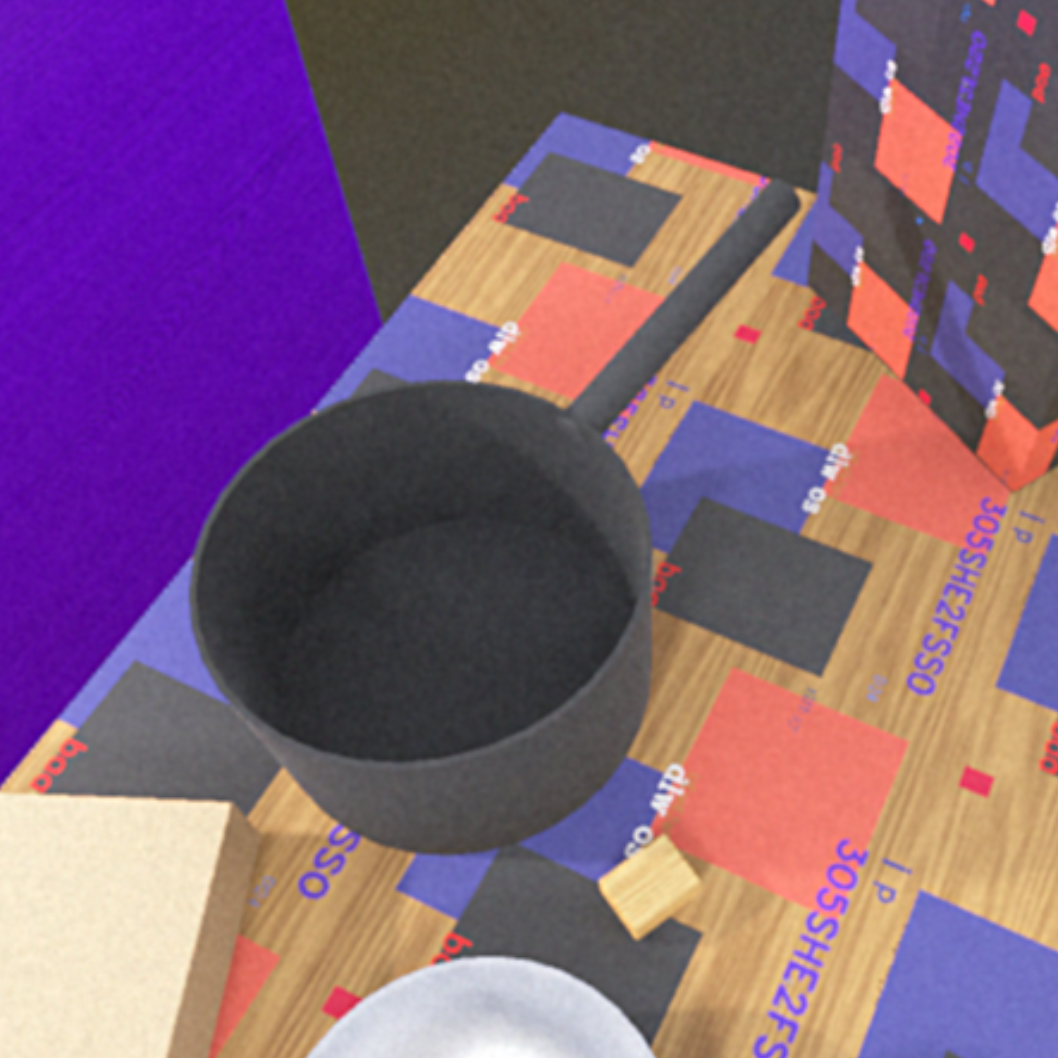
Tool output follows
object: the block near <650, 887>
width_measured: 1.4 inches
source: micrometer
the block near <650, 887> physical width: 1.4 inches
